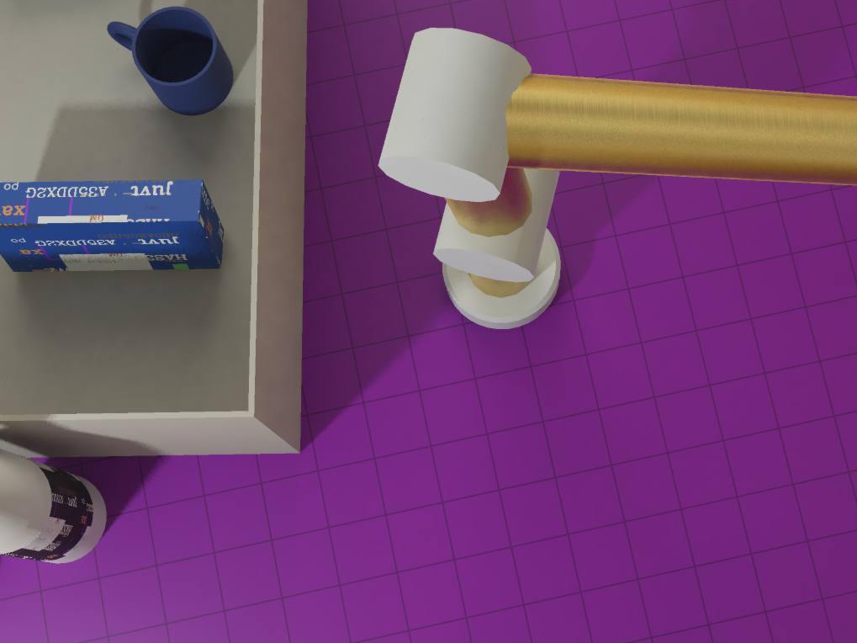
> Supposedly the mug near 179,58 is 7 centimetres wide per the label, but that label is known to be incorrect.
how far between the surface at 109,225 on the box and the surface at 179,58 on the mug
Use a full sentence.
A string stretched from the surface at 109,225 on the box to the surface at 179,58 on the mug would measure 20 centimetres.
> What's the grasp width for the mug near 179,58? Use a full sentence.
The physical width of the mug near 179,58 comes out to 10 centimetres.
